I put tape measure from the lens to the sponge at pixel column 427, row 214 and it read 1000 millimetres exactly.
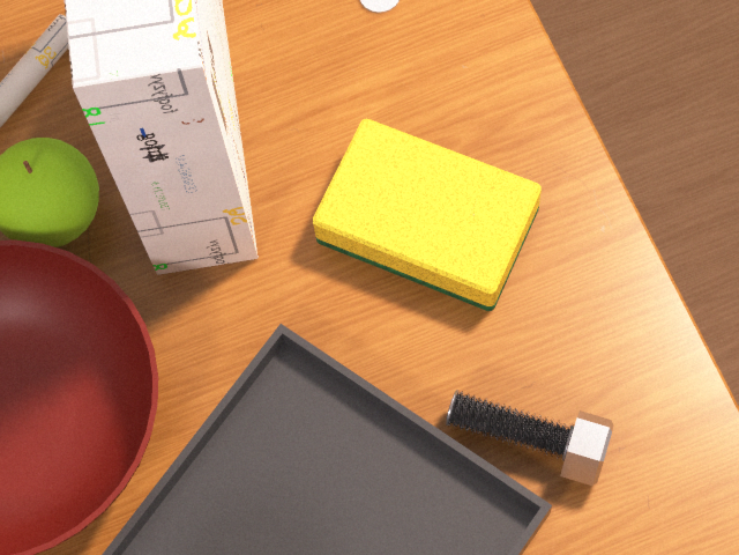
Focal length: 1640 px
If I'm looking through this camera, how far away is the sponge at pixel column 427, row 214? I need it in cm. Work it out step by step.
Depth = 100.0 cm (as stated)
There's nothing to calculate: the depth is 100.0 cm.
